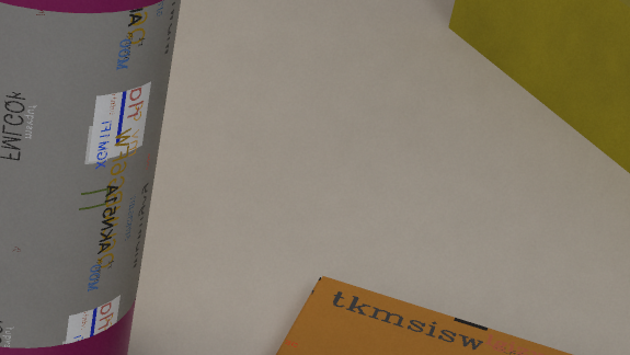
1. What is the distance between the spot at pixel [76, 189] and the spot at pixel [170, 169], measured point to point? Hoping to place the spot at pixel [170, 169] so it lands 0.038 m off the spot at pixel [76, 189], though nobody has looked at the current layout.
Roughly 0.212 m.
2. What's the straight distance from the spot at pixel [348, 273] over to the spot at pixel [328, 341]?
Roughly 0.065 m.
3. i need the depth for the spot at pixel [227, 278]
Roughly 0.551 m.
